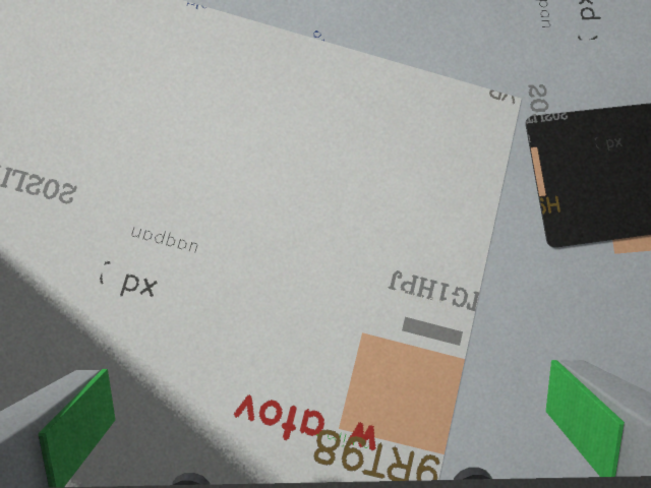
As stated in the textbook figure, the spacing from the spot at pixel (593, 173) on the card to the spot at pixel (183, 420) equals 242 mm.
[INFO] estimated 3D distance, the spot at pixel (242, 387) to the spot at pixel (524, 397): 139 mm
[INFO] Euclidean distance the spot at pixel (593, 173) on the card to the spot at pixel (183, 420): 242 mm
